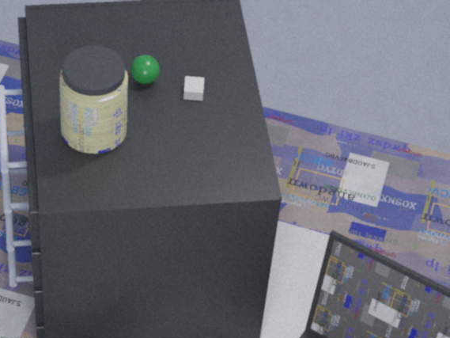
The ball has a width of 0.04 m.
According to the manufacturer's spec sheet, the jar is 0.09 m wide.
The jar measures 0.09 m across.
